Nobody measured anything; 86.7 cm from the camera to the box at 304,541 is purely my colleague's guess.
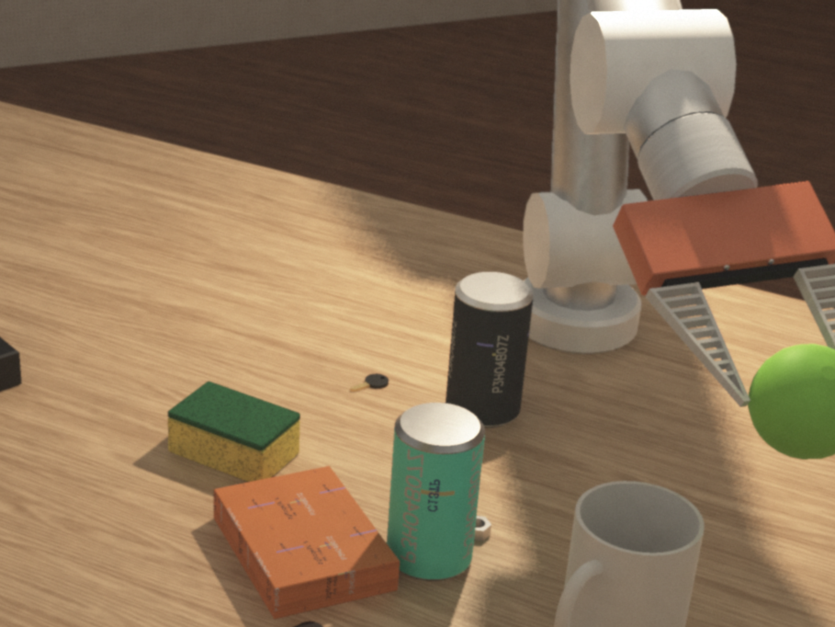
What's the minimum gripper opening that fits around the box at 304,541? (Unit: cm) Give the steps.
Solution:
Distance from the camera ≈ 121.2 cm
Edges: (236, 556), (372, 524)
Span in the image = √((372 - 236)² + (556 - 524)²) = 140 px
Focal length ≈ 1610 px
True span = distance from the camera × span in the image / focal length = 121.2 × 140 / 1610 = 10.5 cm
